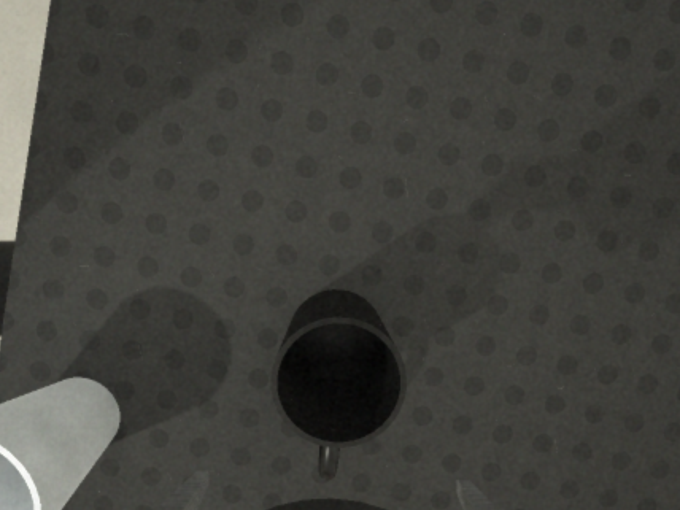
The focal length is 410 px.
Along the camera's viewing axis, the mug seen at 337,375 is 27.8 cm out.
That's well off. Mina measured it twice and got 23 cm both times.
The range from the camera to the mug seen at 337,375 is 23 cm.
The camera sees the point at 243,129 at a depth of 22.3 cm.
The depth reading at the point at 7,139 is 73.4 cm.
